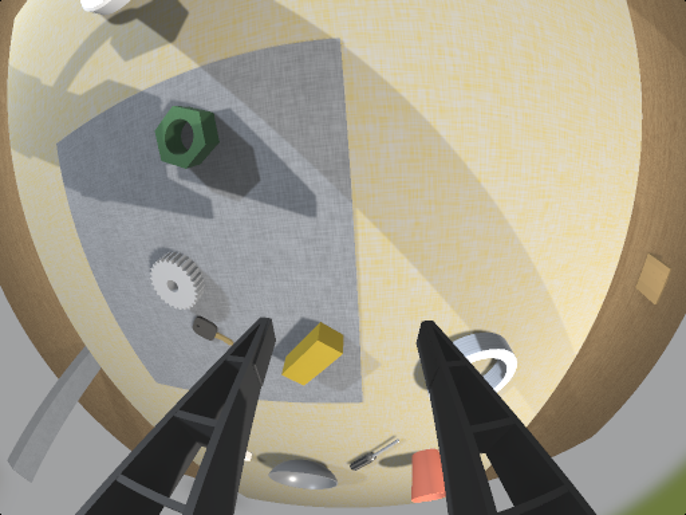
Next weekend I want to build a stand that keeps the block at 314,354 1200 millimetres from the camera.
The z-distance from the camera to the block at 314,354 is 212 millimetres.
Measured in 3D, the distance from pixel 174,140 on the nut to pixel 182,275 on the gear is 106 millimetres.
